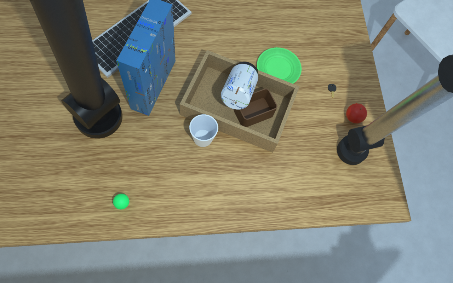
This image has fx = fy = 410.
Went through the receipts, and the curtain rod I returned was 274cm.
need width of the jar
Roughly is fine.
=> 8cm.
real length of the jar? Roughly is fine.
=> 15cm.
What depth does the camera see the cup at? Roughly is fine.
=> 123cm.
